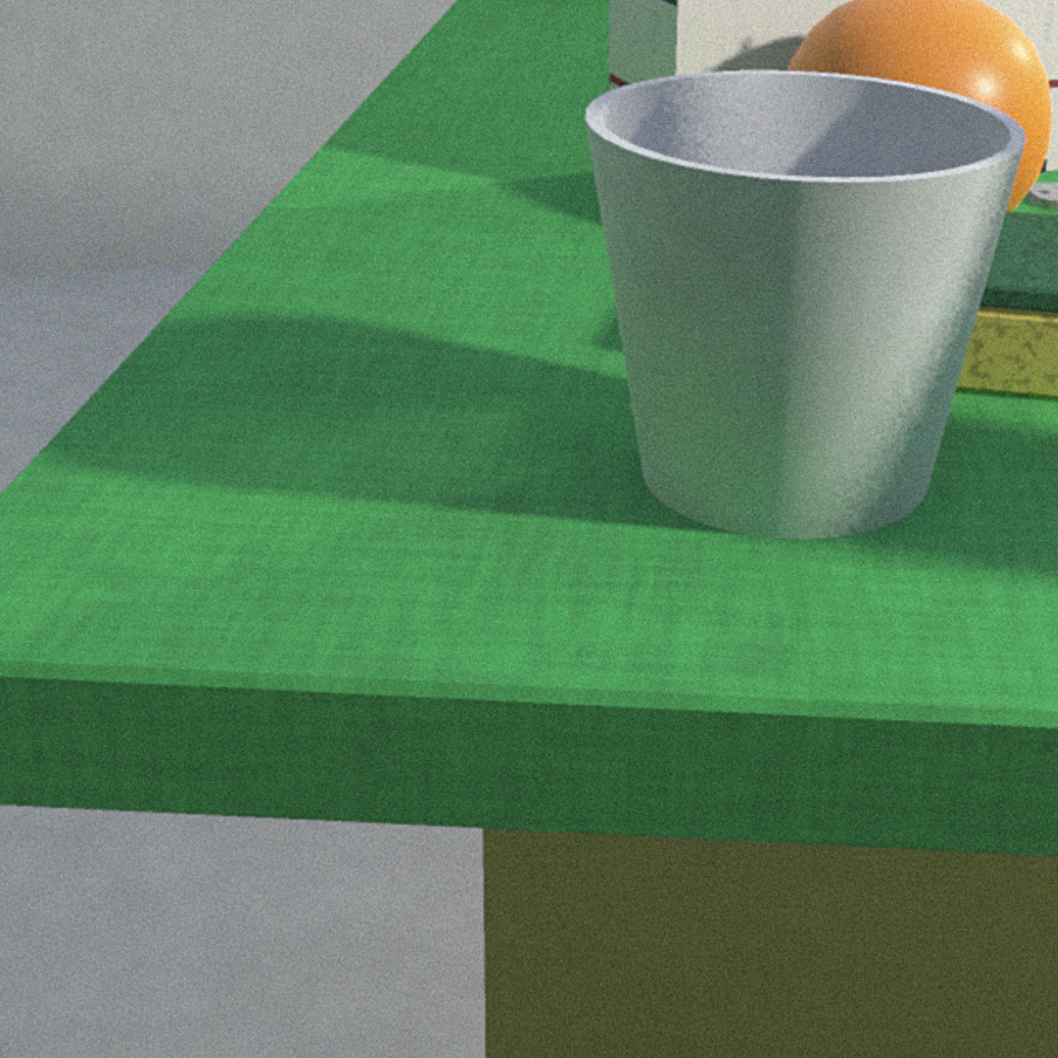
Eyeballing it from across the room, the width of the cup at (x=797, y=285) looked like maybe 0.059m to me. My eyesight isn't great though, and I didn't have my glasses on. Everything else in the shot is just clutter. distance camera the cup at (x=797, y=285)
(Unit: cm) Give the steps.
Real span: about 7.2 cm
Opposite edges: (616, 304), (979, 304)
Span in pixels = 979 - 616 = 363 px
Focal length: about 1820 px
Distance = focal length * real span / span in pixels = 1820 * 7.2 / 363 = 36.1 cm
